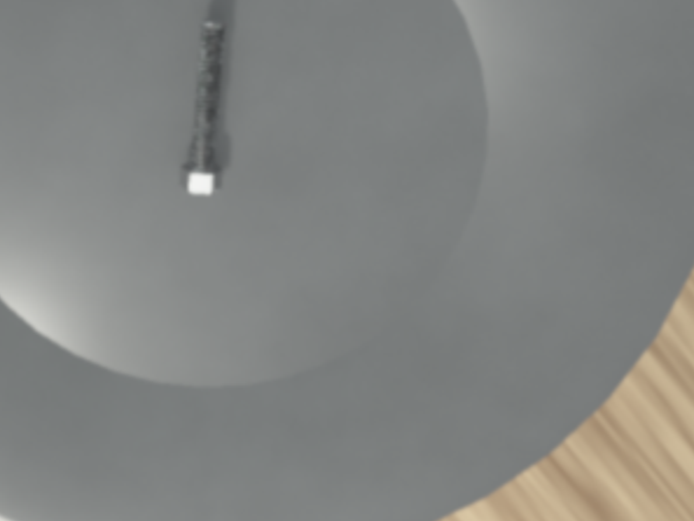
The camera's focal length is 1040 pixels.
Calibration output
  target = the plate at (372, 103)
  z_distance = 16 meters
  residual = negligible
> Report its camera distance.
16 meters can't be right. It looks like about 0.262 meters.
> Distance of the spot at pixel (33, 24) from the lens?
Roughly 0.244 meters.
